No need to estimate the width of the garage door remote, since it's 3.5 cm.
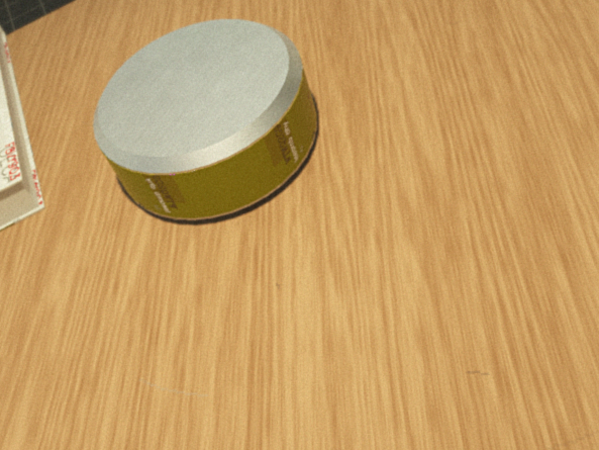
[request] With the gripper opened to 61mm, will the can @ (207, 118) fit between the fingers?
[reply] No.
